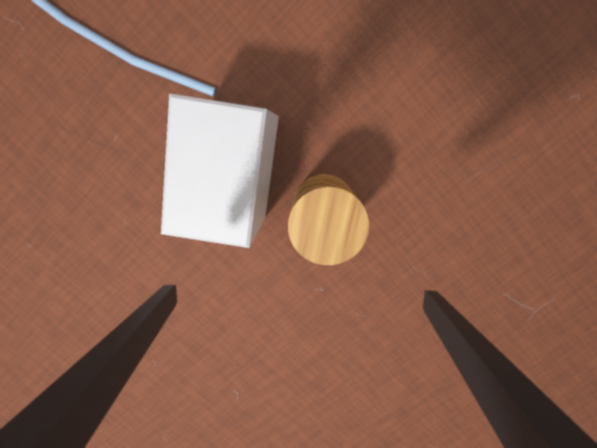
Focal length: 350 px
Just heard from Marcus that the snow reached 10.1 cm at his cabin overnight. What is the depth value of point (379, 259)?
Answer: ~19 cm.
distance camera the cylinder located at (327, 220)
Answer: ~13.9 cm.
